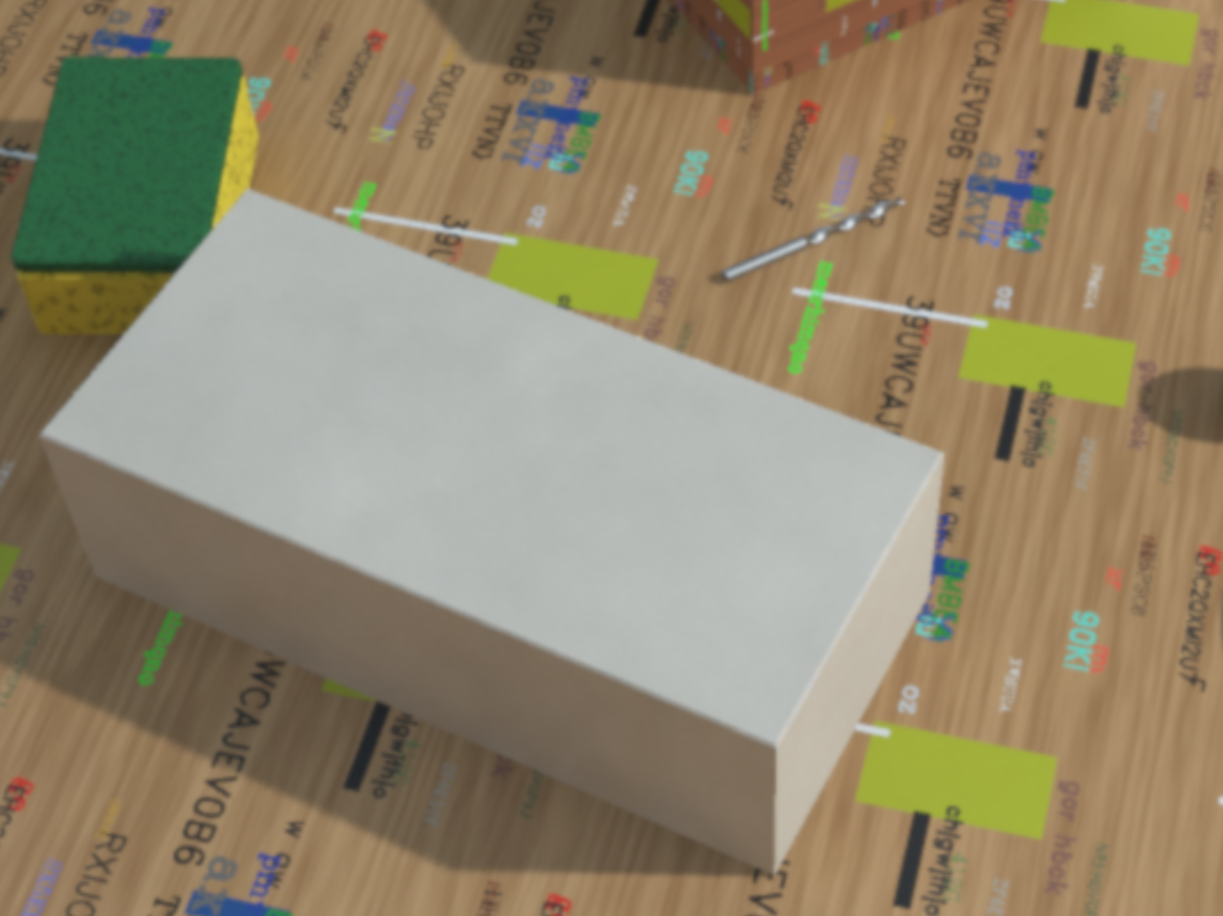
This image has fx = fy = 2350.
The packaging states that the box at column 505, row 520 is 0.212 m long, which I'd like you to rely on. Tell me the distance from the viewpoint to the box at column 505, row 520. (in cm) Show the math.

Physical span ~ 21.2 cm (your figure)
Edges: (120, 339), (883, 675)
Apparent span = sqrt((883 - 120)**2 + (675 - 339)**2) = 834 px
Distance from the camera = focal length * physical span / apparent span = 2350 * 21.2 / 834 = 59.7 cm
